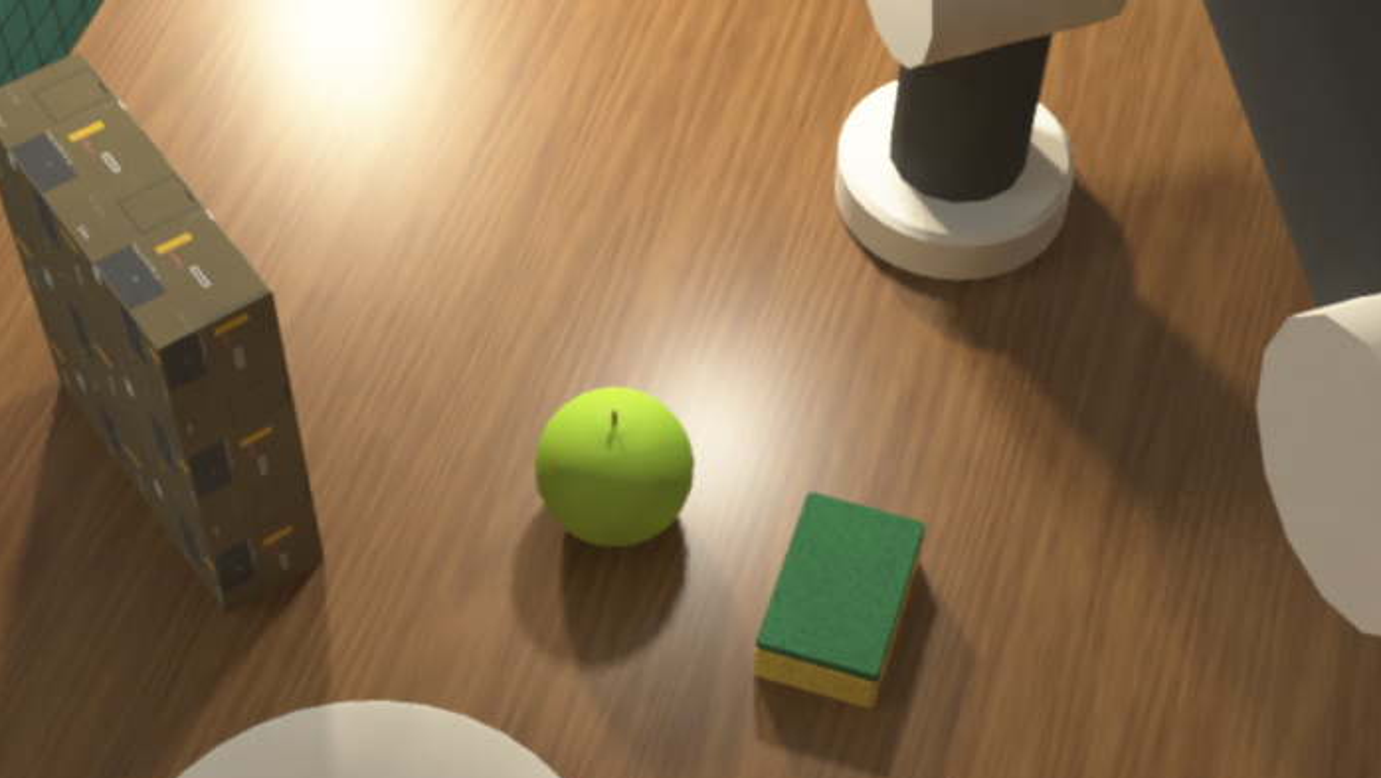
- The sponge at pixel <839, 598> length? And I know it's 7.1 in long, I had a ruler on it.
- 7.1 in.
